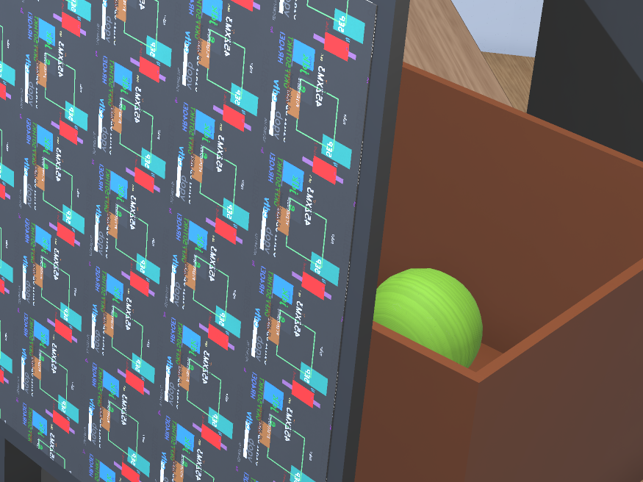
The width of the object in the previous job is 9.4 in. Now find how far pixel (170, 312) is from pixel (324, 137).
Somewhere around 6.1 in.
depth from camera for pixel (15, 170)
Its depth is about 39.5 in.
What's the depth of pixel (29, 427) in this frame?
I'd say 42.1 in.
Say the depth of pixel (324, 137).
The camera is 32.7 in from pixel (324, 137).
